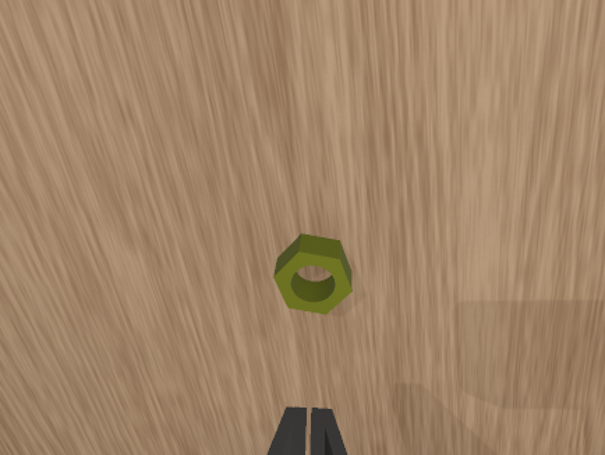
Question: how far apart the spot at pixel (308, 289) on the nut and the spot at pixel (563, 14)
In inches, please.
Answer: ~3.7 inches

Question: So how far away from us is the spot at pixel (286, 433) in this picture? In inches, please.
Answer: ~3.8 inches

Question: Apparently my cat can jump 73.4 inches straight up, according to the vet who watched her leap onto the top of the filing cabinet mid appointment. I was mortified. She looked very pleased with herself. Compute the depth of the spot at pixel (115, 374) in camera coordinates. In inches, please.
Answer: ~7.3 inches

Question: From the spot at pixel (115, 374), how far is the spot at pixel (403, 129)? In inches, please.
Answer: ~5 inches

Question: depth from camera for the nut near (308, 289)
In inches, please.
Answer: ~6.2 inches

